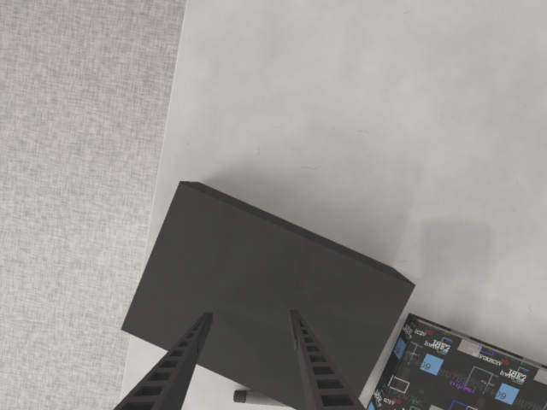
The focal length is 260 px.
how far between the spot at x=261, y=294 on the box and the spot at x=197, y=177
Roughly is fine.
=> approximately 4 in
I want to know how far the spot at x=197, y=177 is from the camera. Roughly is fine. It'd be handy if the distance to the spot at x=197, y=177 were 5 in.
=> approximately 8 in
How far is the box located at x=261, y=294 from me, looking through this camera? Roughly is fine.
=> approximately 6 in
